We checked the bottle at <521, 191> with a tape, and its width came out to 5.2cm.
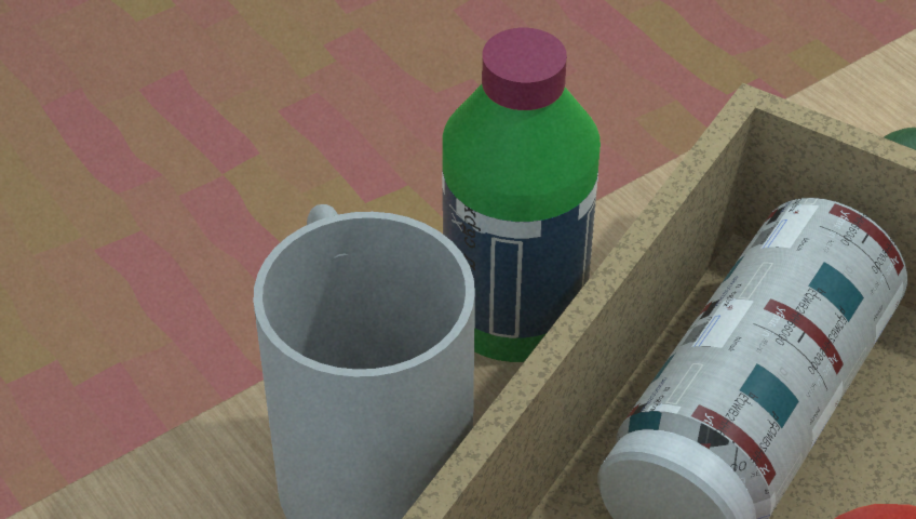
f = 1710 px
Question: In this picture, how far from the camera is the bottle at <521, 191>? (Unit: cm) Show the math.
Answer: Physical span ≈ 5.2 cm (from the question)
Opposite edges: (443, 192), (595, 197)
Span in the image = √((595 − 443)² + (197 − 192)²) = 152 px
Depth = focal length × physical span ÷ span in the image = 1710 × 5.2 ÷ 152 = 58.5 cm
